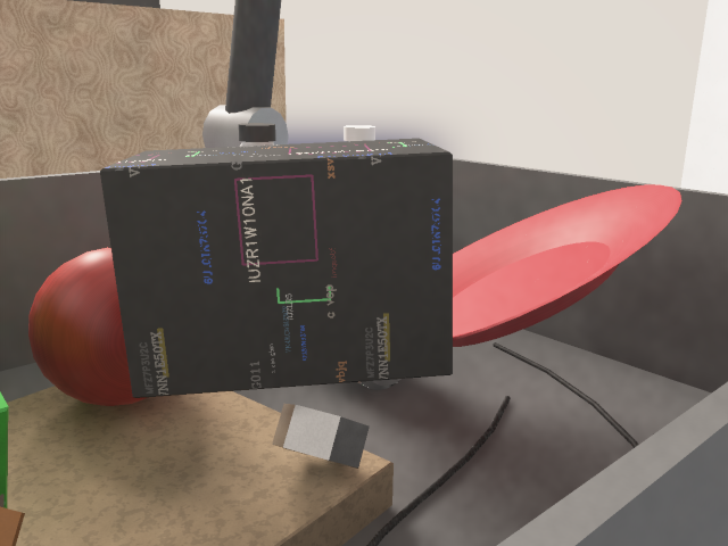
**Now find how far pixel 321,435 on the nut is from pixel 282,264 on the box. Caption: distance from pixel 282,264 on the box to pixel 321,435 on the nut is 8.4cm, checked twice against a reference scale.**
8.4cm

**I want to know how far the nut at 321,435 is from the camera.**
30.1cm

